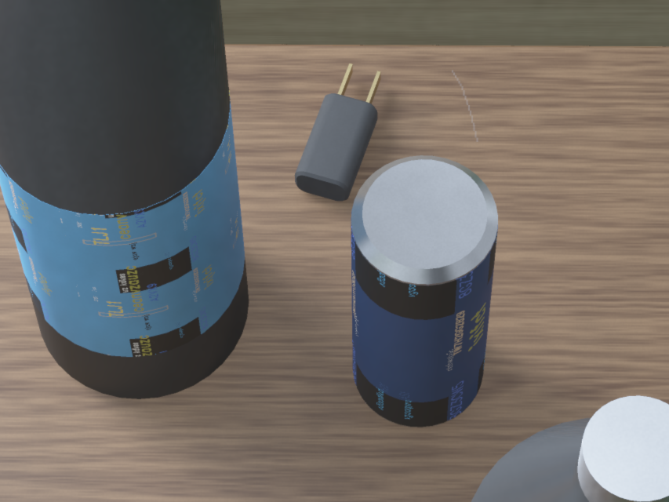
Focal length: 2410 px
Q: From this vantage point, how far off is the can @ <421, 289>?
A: ~33.9 in.
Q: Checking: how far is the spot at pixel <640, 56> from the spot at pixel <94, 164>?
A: ~12.9 in.
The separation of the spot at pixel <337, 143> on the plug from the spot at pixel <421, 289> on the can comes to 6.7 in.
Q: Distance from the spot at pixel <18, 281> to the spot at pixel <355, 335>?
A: ~6.3 in.
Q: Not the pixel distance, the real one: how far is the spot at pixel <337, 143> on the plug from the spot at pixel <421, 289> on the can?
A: 6.7 in.
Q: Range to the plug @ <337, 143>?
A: ~40.2 in.
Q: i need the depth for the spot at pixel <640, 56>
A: ~41.8 in.
